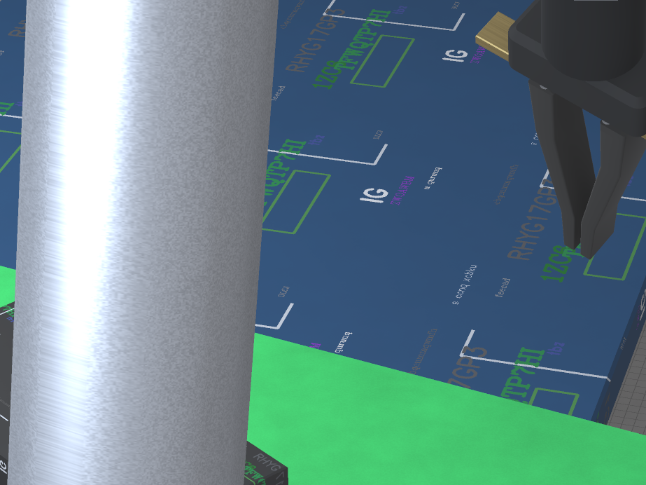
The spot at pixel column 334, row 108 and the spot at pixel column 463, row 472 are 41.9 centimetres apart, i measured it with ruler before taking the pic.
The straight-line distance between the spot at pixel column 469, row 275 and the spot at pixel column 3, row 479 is 34.6 centimetres.
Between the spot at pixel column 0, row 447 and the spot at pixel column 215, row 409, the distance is 48.8 centimetres.
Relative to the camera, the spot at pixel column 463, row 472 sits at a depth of 139.3 centimetres.
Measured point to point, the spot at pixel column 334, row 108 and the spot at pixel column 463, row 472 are 41.9 centimetres apart.
